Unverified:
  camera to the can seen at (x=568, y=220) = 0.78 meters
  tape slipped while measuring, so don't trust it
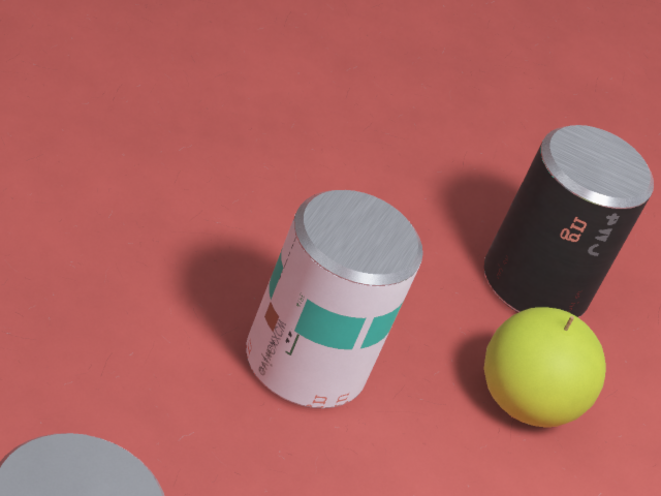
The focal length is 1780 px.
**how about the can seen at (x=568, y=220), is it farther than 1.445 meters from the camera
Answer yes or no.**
no

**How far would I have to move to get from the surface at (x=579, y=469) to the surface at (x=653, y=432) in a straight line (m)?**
Roughly 0.068 meters in a straight line.

